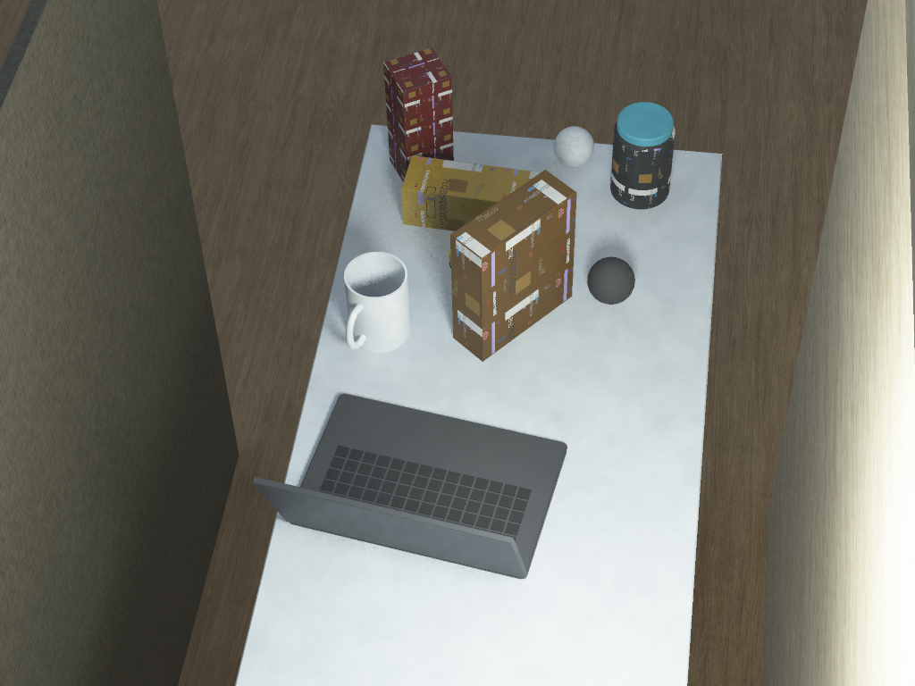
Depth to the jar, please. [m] 2.62 m.
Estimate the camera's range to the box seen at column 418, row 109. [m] 2.64 m.
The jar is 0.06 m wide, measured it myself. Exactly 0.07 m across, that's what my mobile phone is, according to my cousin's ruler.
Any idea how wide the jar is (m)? 0.06 m.
